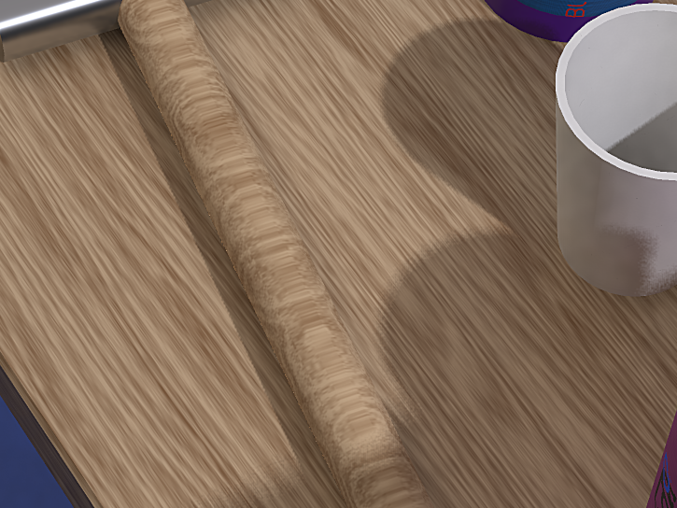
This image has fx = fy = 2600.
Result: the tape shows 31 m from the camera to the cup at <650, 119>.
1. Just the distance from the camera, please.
That 31 m doesn't fit this picture. I'd estimate 0.887 m.
